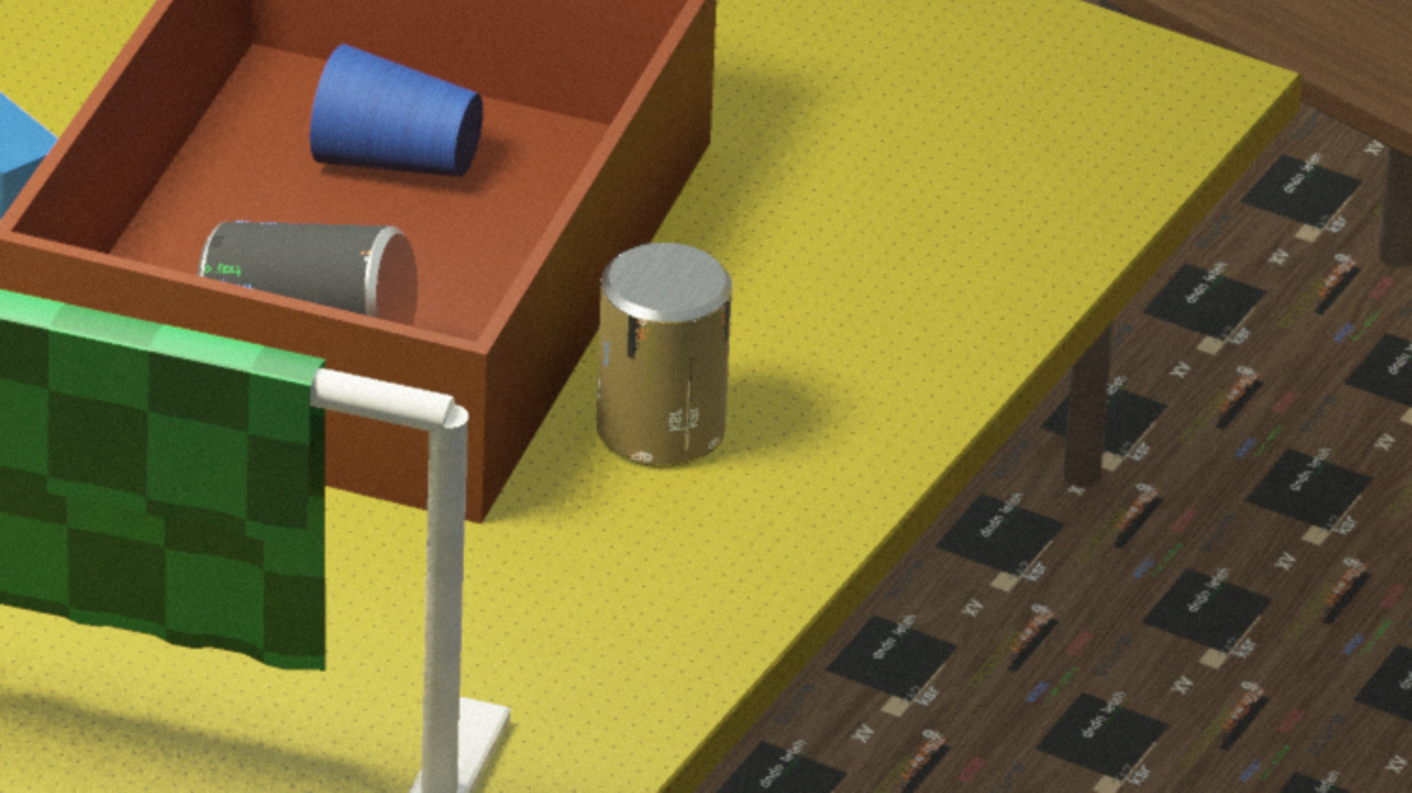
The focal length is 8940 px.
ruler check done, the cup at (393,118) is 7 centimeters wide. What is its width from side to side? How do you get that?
Real size ≈ 7.0 cm (your figure)
Answer: 7.0 cm
